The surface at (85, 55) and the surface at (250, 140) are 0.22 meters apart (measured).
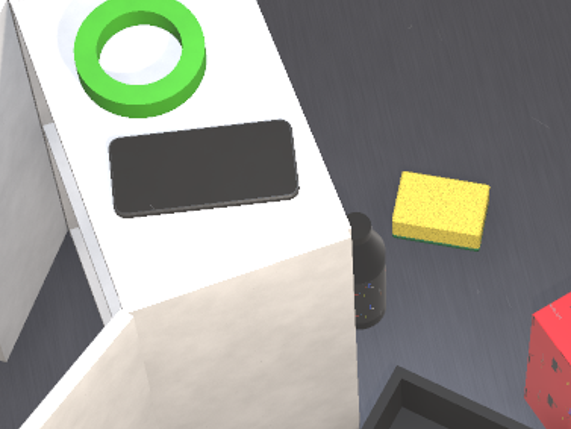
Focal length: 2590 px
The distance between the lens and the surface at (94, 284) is 3.58 meters.
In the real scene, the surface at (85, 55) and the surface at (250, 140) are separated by 0.22 meters, point to point.
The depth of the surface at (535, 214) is 3.63 meters.
